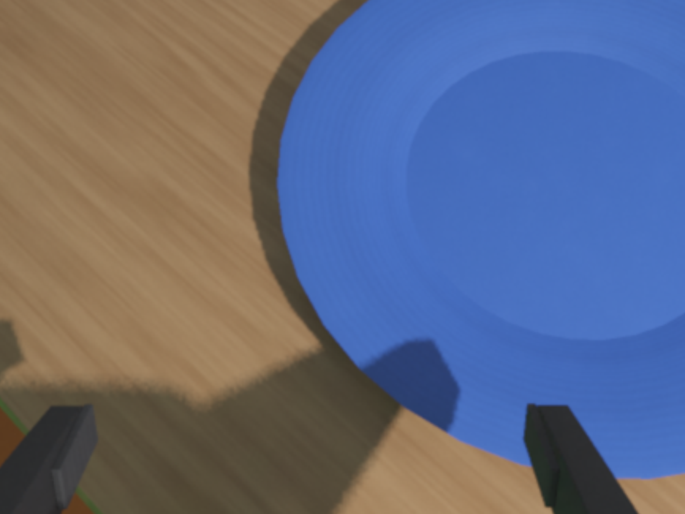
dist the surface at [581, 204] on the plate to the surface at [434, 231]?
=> 1.9 in
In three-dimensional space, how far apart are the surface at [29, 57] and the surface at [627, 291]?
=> 8.9 in
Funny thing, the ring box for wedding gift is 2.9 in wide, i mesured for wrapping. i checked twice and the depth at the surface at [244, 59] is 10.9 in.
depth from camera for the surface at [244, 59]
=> 10.9 in
